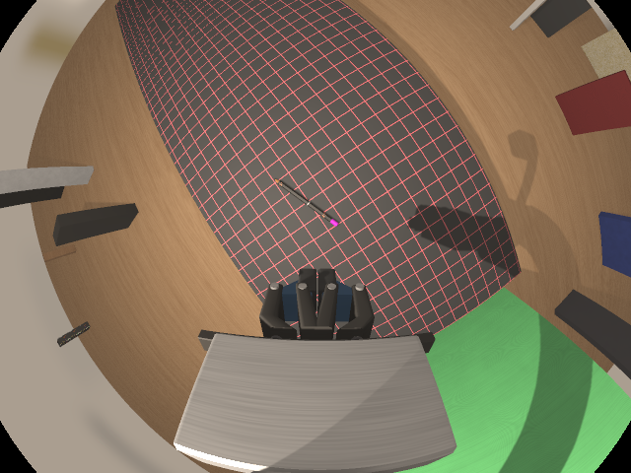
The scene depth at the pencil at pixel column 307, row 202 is 0.392 m.
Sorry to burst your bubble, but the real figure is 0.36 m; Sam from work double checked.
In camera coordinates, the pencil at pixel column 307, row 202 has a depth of 0.36 m.
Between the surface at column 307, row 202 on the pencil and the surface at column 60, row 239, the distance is 1.302 m.
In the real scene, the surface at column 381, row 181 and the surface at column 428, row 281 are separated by 0.192 m, point to point.
